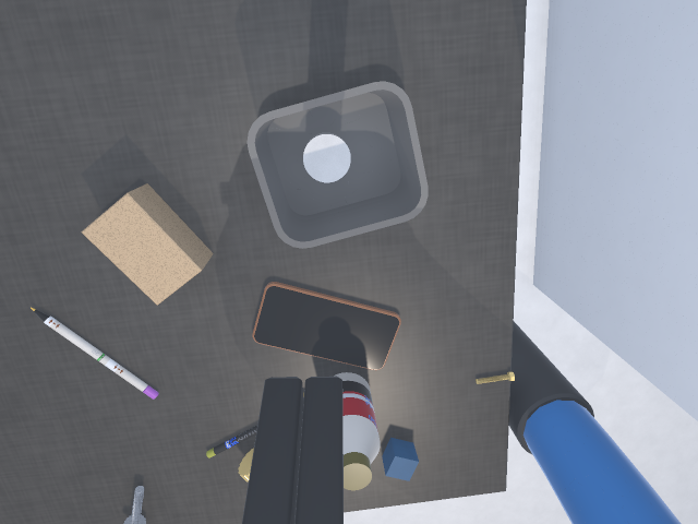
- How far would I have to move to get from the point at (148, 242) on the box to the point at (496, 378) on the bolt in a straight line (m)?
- Just about 0.379 metres.
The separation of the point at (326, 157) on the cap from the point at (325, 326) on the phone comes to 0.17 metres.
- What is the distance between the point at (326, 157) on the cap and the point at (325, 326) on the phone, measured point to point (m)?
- According to the information above, 0.17 metres.
